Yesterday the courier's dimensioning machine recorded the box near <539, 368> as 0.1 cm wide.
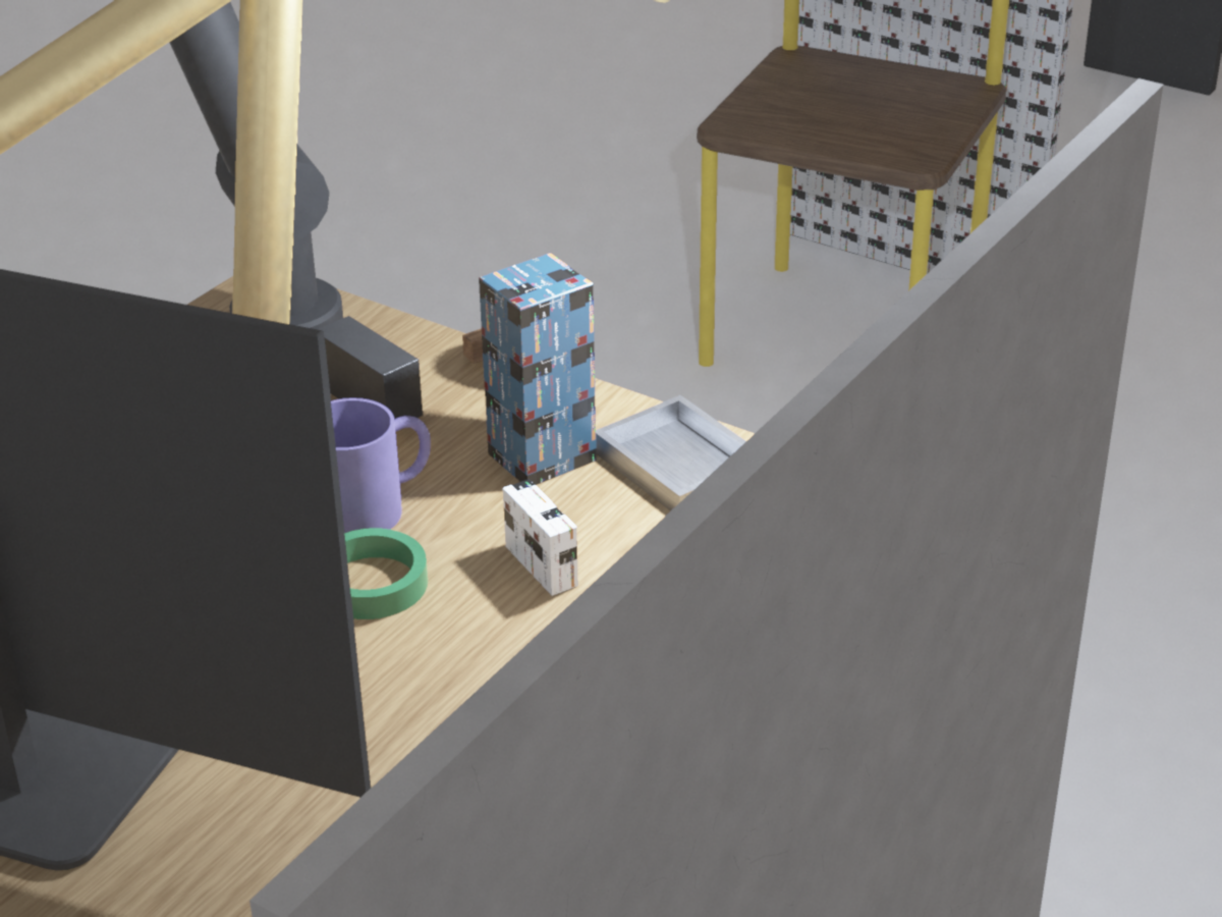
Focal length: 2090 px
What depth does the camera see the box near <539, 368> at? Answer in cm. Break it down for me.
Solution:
0.1 cm can't be right, so I'll go by the picture.
Real size ≈ 10.0 cm
Edges: (484, 372), (594, 366)
Size in pixels = √((594 − 484)² + (372 − 366)²) = 110 px
Distance = focal length × real size ÷ size in pixels = 2090 × 10.0 ÷ 110 = 190.0 cm
